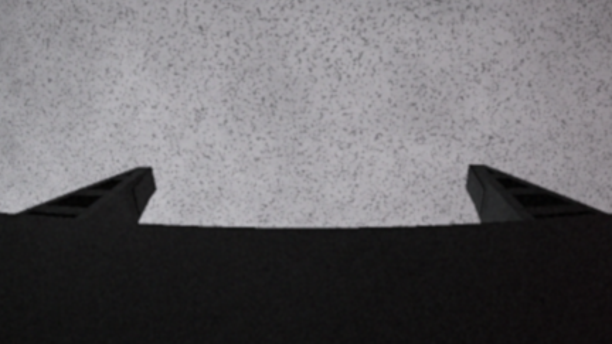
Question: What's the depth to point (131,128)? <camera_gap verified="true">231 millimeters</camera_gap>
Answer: It's 231 millimeters away.

